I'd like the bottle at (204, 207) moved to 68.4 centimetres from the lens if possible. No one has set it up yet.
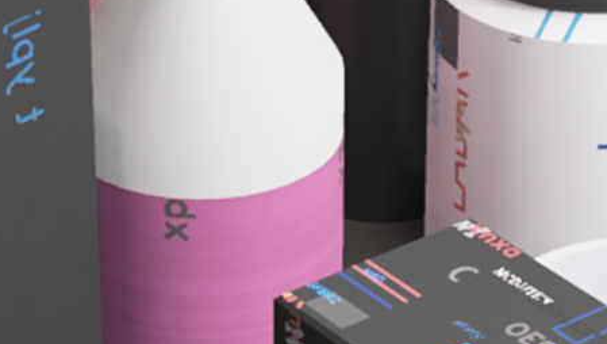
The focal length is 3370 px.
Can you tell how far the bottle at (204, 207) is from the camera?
approx. 70.1 centimetres
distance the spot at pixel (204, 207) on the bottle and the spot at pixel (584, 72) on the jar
approx. 11.1 centimetres
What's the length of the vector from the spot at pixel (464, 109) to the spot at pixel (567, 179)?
approx. 2.9 centimetres
